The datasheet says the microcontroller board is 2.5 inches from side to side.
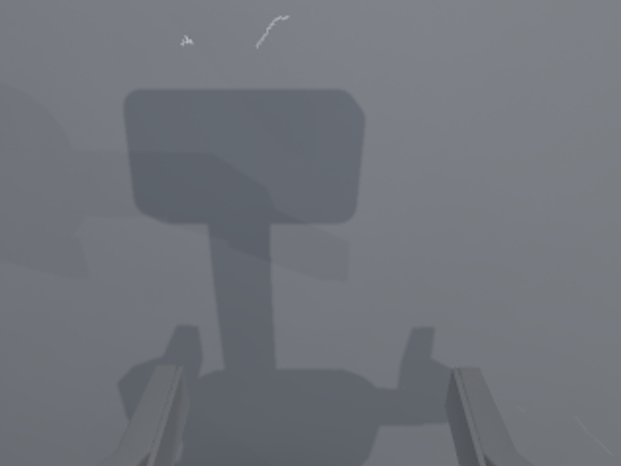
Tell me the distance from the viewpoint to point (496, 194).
5.4 inches
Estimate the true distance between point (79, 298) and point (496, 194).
5 inches
